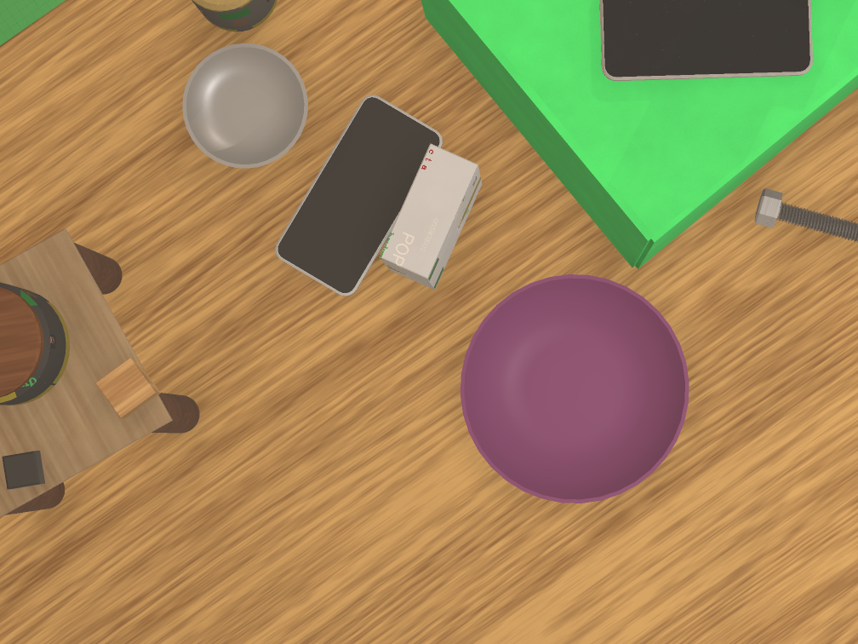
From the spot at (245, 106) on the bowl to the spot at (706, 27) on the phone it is 0.47 m.
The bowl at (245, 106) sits 2.31 m from the camera.
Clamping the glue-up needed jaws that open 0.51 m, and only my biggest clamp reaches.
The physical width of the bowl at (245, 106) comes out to 0.1 m.
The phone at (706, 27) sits 1.99 m from the camera.
